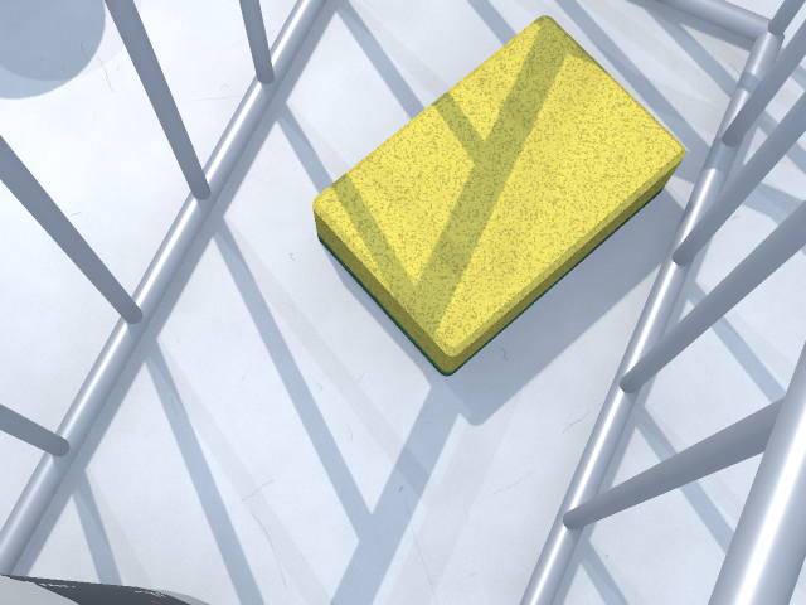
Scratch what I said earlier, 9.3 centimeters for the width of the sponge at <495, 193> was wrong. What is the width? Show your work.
Depth ≈ 34.6 cm
Edge pixels: (426, 108), (569, 271)
Size in the image = sqrt((569 - 426)^2 + (271 - 108)^2) = 217 px
Focal length ≈ 1080 px
Real size = depth * size in the image / focal length = 34.6 * 217 / 1080 = 7.0 cm
